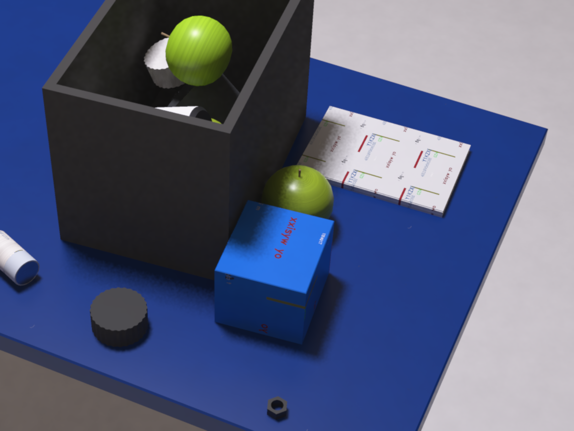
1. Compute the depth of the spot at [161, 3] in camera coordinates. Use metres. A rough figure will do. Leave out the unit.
1.5
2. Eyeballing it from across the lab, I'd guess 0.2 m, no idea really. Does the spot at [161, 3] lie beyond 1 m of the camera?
Yes
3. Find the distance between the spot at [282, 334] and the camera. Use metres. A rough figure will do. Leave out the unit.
1.3
